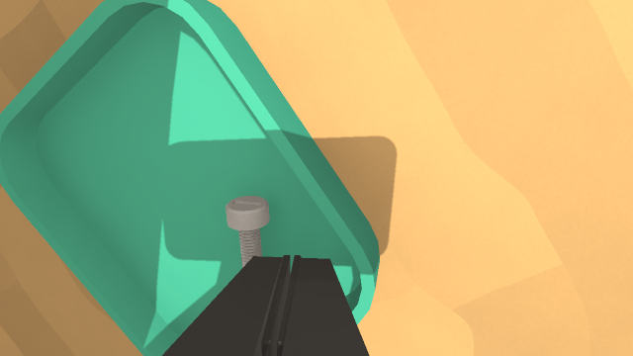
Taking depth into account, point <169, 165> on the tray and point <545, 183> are 10 cm apart.
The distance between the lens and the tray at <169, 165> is 11.3 cm.
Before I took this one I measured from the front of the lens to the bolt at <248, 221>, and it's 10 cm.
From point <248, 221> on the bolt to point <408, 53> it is 5.7 cm.
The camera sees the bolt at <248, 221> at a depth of 10 cm.
